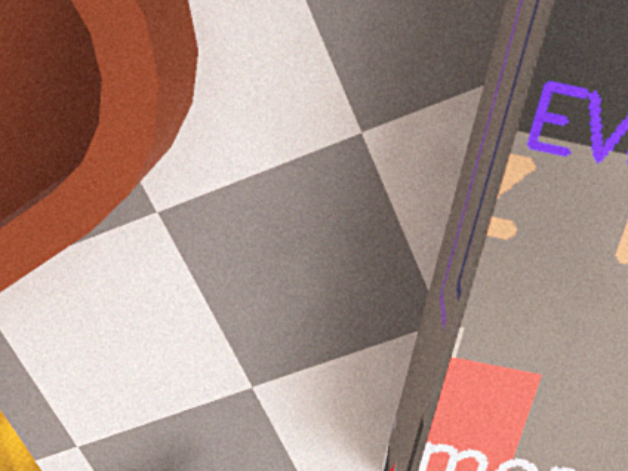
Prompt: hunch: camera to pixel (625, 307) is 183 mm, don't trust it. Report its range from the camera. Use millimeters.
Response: 109 mm

